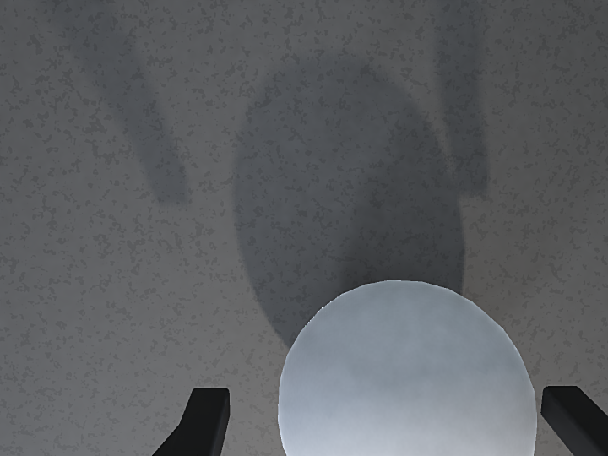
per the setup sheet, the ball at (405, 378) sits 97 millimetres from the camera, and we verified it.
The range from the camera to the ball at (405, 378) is 97 millimetres.
